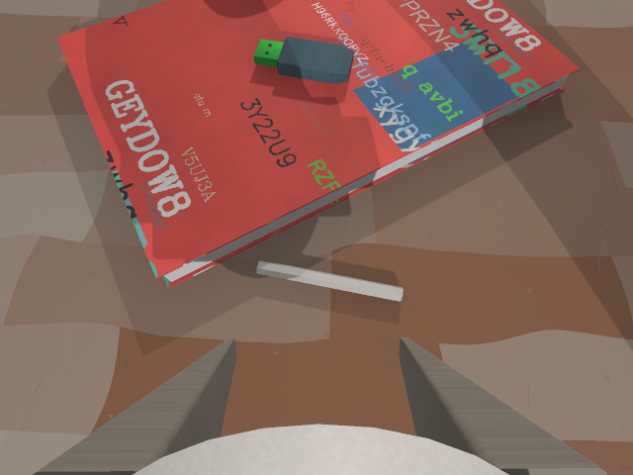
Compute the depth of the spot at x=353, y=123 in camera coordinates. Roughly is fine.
Looks like 17 cm.
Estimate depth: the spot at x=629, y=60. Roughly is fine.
The spot at x=629, y=60 sits about 20 cm away.
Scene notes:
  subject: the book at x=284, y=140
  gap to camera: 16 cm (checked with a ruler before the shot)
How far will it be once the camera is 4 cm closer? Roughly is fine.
That comes to 12 cm.
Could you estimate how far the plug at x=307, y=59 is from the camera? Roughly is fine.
17 cm.
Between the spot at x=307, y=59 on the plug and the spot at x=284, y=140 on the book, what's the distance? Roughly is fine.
Straight line: 4 cm.
